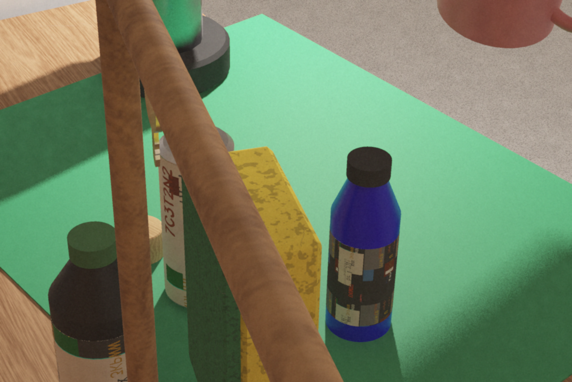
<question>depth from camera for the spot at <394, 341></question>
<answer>82.7 centimetres</answer>
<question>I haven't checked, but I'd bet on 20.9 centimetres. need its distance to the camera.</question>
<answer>82.7 centimetres</answer>
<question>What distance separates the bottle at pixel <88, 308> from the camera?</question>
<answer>69 centimetres</answer>
